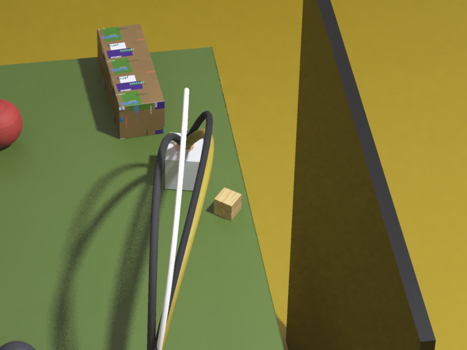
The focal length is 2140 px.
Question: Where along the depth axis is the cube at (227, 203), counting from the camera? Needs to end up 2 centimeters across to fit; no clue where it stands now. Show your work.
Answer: Actual span ≈ 4.4 cm
Endpoints: (214, 198), (241, 209)
Span in pixels = √((241 - 214)² + (209 - 198)²) = 29 px
Depth = focal length · actual span / span in pixels = 2140 · 4.4 / 29 = 324.7 cm
